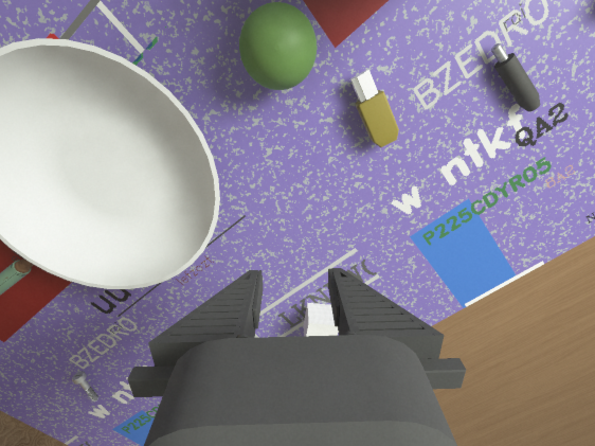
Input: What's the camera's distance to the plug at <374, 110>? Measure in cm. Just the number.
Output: 21.2
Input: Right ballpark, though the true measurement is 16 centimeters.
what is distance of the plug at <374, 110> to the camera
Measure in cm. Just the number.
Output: 16
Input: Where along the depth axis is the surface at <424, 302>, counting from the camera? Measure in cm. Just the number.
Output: 22.4
